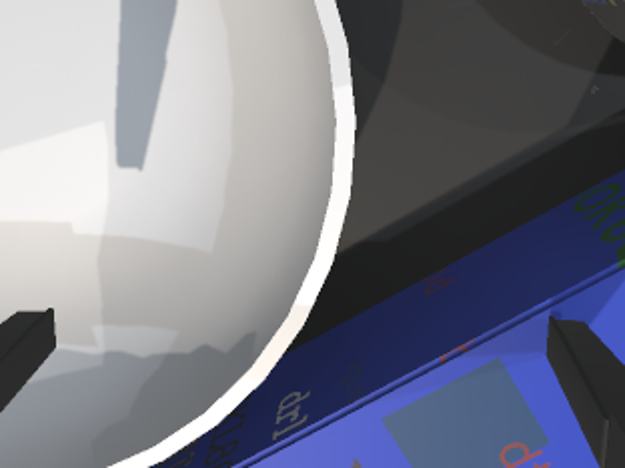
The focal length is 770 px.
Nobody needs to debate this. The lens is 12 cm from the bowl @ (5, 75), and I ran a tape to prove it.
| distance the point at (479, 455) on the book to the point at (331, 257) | 3.5 cm. |
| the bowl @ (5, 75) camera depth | 12 cm. |
